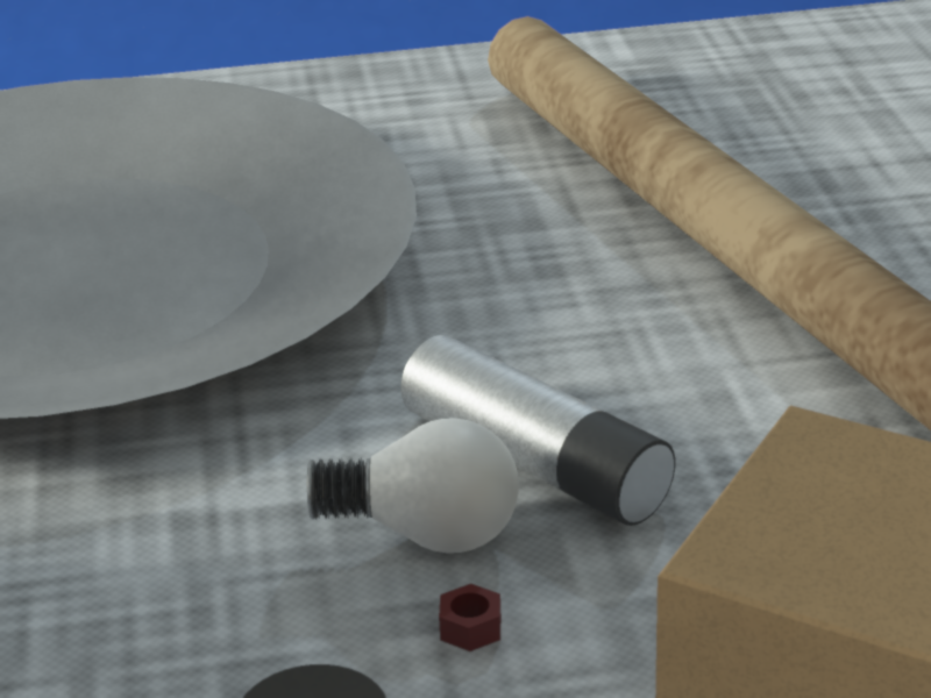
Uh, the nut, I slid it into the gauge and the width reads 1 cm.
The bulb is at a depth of 32.2 cm.
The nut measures 1 cm across.
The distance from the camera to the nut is 32 cm.
